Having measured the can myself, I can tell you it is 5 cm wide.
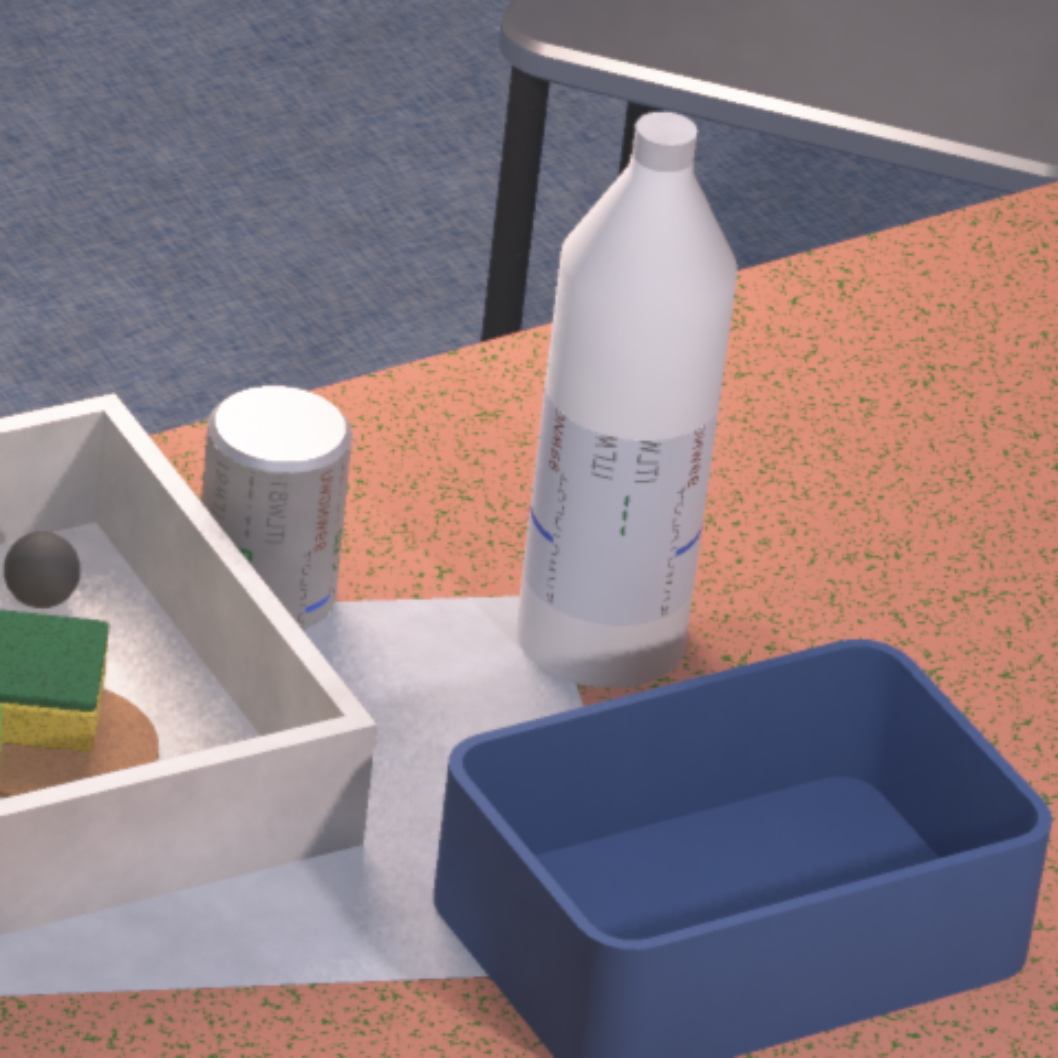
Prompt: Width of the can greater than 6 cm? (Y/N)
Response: N

